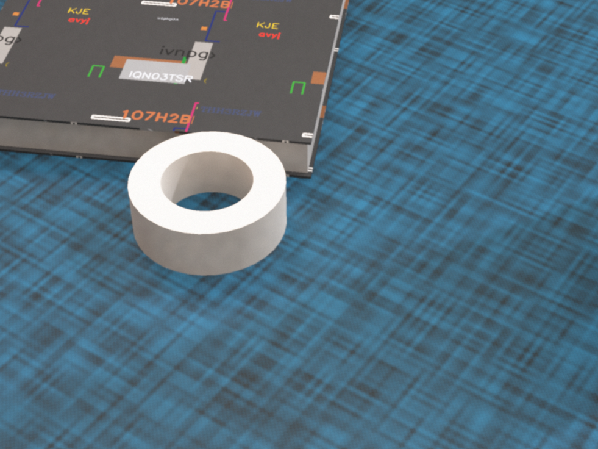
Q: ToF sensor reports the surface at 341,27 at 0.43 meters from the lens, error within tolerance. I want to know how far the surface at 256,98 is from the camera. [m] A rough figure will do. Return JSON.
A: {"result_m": 0.38}
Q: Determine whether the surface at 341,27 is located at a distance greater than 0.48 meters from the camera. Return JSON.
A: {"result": false}
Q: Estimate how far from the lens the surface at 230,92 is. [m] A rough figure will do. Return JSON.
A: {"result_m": 0.38}
